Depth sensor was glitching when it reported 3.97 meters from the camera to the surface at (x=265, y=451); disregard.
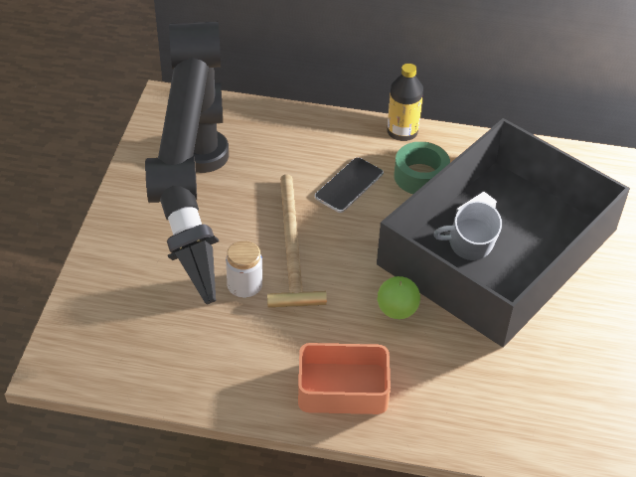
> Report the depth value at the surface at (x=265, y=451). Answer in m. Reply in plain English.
That's 2.93 meters.
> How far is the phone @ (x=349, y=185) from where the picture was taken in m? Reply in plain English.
I'd say 2.29 meters.
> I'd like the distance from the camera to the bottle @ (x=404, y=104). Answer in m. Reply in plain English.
Maybe 2.32 meters.
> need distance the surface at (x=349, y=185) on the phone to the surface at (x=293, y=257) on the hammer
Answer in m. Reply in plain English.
Around 0.25 meters.
